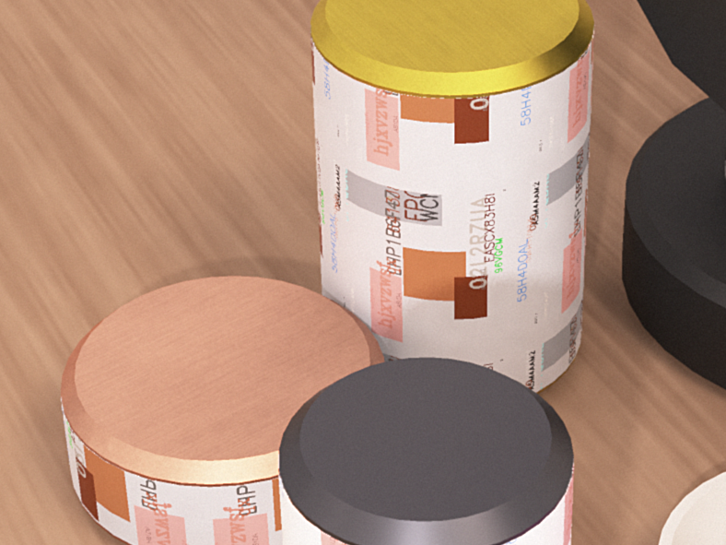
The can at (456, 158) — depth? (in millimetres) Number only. 544
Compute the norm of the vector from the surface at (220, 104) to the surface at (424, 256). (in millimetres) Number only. 190
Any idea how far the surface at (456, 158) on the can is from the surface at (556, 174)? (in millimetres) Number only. 31
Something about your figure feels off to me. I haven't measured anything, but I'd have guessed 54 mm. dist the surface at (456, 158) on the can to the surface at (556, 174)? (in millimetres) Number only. 31
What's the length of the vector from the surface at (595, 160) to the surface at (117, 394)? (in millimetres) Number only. 212
